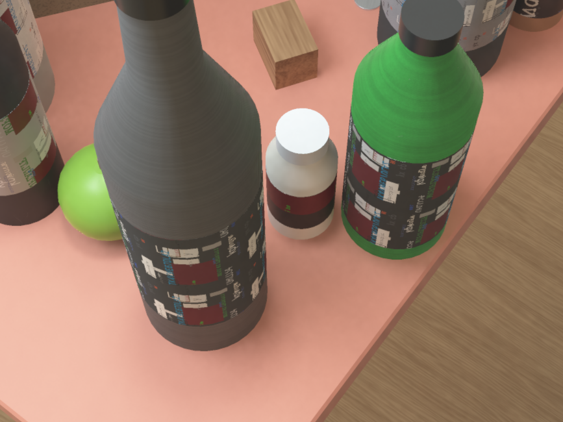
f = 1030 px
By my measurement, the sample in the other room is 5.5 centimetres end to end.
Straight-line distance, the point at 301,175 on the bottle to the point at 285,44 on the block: 13.2 centimetres.
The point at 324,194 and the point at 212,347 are 11.2 centimetres apart.
